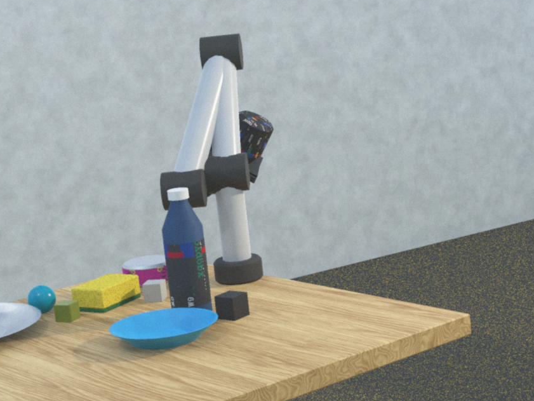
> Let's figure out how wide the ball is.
About 0.04 meters
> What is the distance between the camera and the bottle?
About 2.05 meters
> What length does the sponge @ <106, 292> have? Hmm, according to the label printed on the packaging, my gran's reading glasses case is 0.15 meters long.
About 0.1 meters
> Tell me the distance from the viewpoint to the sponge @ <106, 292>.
About 2.16 meters
